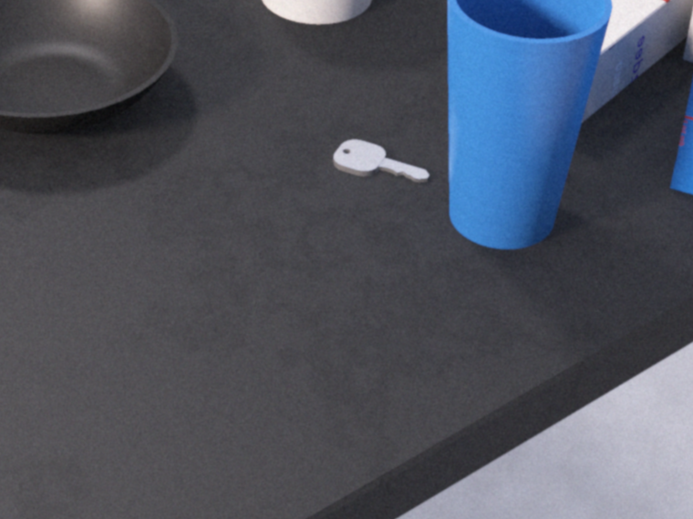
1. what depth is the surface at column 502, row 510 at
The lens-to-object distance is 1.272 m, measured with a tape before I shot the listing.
1.272 m
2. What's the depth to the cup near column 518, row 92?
roughly 0.496 m
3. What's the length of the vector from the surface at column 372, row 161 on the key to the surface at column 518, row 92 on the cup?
roughly 0.088 m
